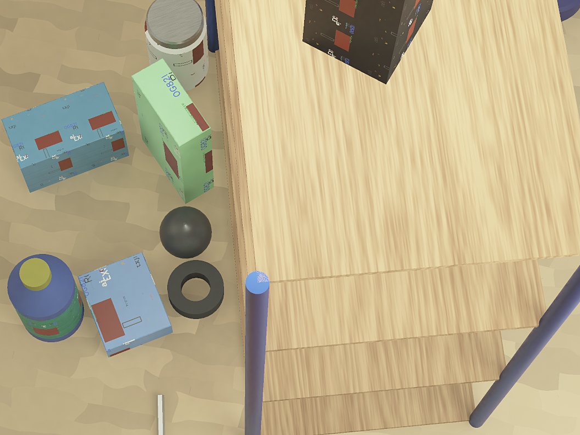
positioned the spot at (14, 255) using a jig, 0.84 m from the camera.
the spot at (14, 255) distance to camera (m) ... 0.84
